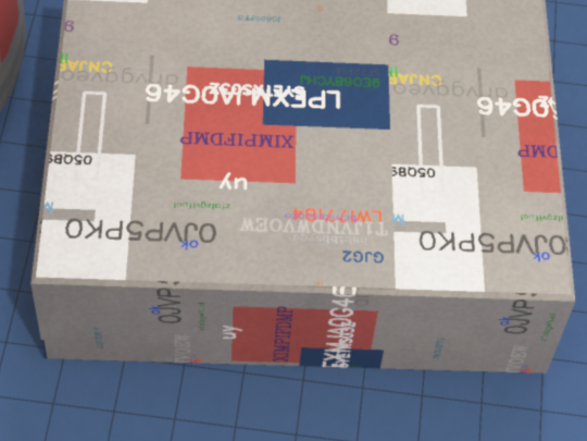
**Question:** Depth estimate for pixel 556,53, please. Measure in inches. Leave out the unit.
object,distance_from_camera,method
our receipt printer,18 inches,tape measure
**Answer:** 12.4

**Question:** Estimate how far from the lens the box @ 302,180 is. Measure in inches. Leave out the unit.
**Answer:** 10.3

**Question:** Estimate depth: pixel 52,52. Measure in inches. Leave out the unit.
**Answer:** 12.2

